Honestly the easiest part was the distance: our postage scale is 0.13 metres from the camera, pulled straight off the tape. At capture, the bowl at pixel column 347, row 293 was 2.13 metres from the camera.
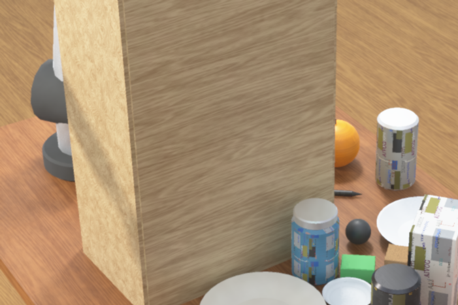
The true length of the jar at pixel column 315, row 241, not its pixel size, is 0.14 metres.
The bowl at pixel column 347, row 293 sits 2.13 metres from the camera.
